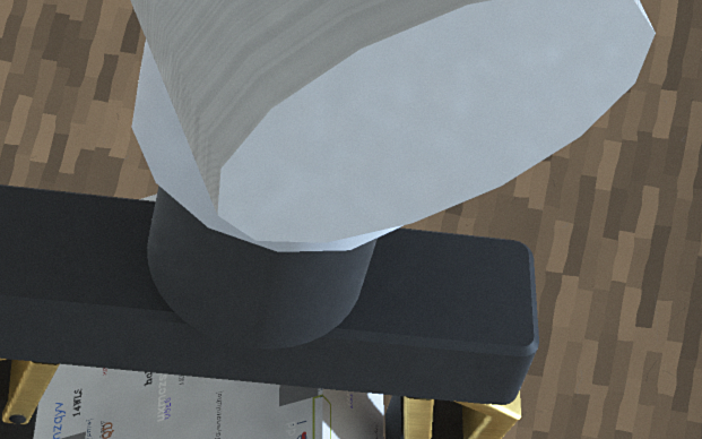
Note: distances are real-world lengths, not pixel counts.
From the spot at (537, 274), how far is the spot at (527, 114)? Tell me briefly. Just about 1528mm.
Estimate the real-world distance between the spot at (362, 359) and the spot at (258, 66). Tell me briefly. Approximately 164mm.
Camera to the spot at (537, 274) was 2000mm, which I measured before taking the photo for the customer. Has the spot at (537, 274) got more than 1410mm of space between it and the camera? yes
